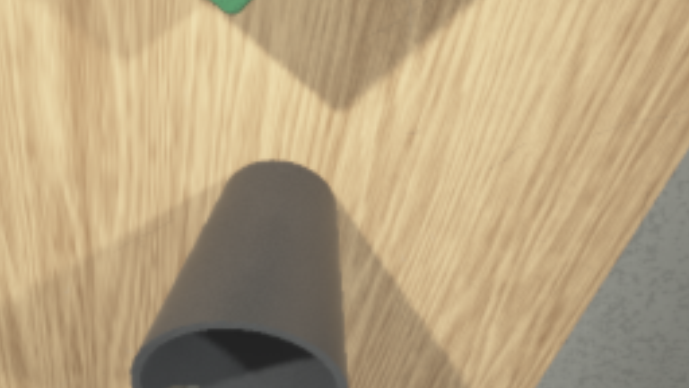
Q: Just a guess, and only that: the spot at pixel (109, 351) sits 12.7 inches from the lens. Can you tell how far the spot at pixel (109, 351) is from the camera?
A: around 13.3 inches
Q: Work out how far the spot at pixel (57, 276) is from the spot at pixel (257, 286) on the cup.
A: around 5.8 inches
